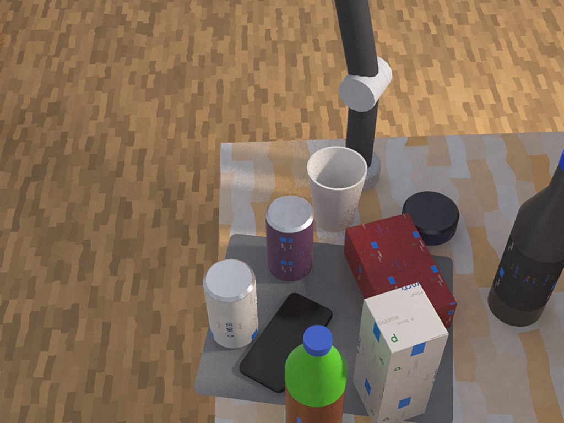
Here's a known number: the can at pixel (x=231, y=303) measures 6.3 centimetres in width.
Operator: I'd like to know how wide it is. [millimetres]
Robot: 63mm
